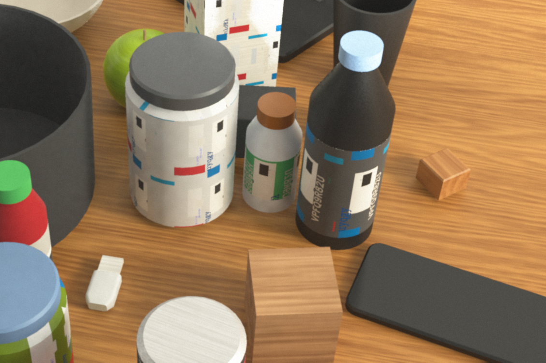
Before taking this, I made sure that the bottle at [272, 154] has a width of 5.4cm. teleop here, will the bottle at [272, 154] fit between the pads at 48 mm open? No
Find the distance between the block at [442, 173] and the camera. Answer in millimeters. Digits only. 1073
